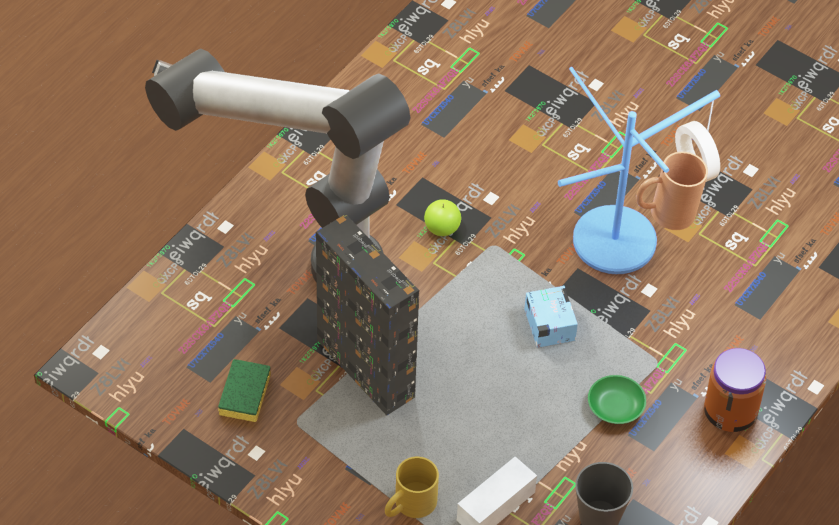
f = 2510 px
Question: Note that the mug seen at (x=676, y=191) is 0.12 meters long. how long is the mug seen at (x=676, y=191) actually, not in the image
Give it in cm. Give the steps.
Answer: Real size ≈ 12.0 cm (your figure)
So the length is 12.0 cm.
